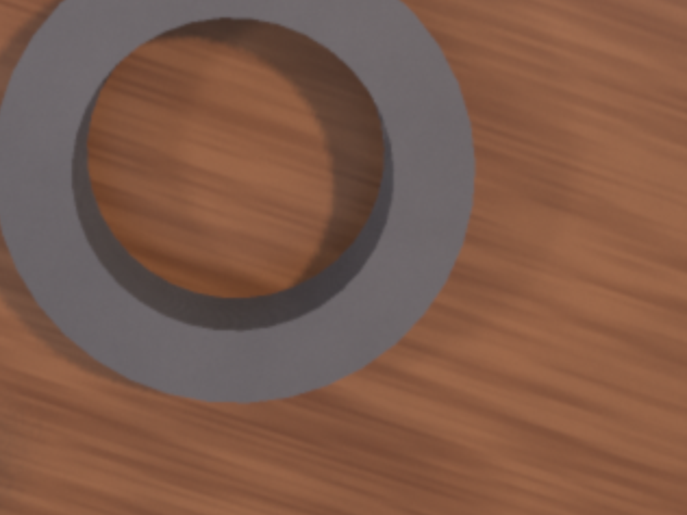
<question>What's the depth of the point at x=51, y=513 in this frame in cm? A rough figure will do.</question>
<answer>32 cm.</answer>
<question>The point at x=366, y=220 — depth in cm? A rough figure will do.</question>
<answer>30 cm.</answer>
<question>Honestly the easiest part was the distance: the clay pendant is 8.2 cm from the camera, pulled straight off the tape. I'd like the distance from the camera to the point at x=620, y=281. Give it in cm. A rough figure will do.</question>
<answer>31 cm.</answer>
